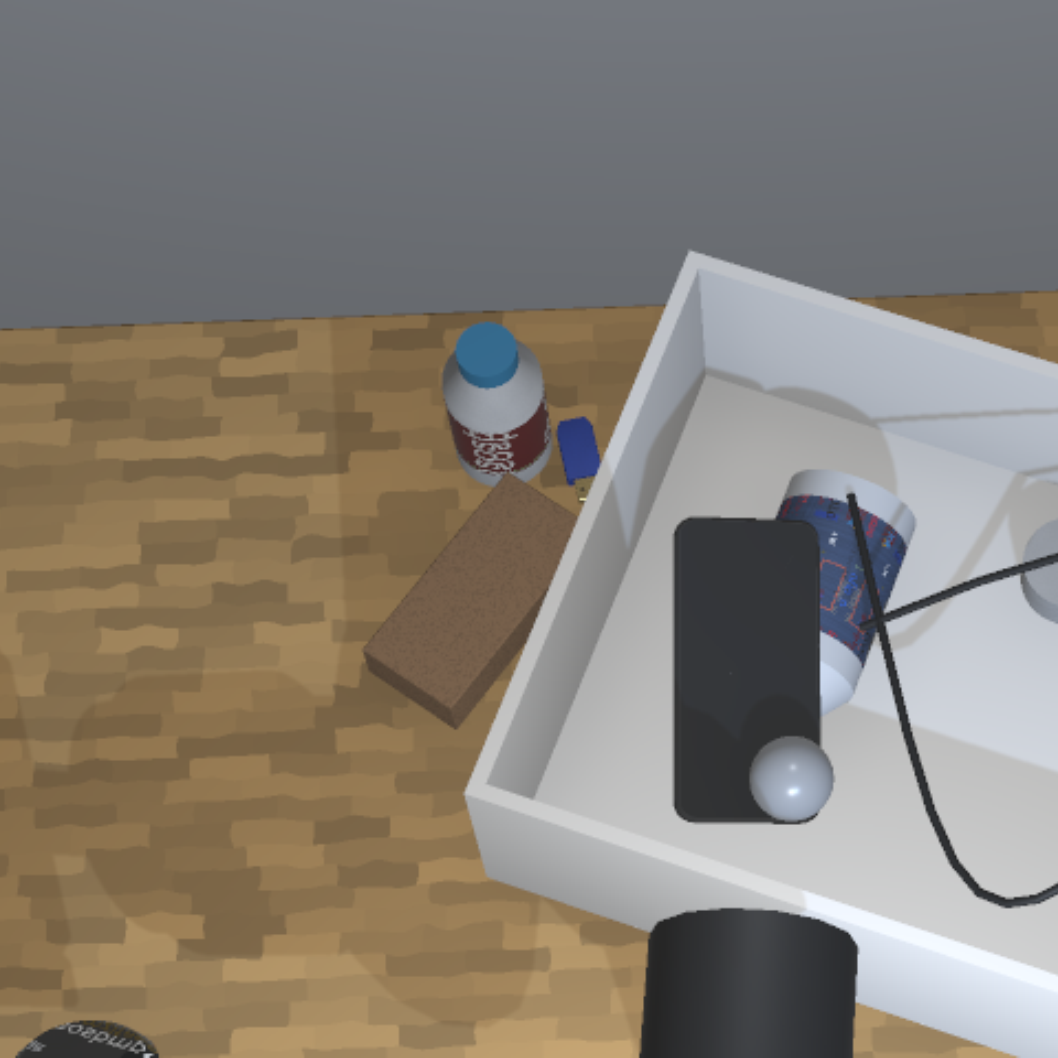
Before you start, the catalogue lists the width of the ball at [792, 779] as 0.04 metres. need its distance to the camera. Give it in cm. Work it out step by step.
Actual size = 4.0 cm (as stated)
Edges: (750, 778), (832, 778)
Apparent size = 832 - 750 = 82 px
Focal length ≈ 3540 px
Distance = focal length * actual size / apparent size = 3540 * 4.0 / 82 = 172.7 cm
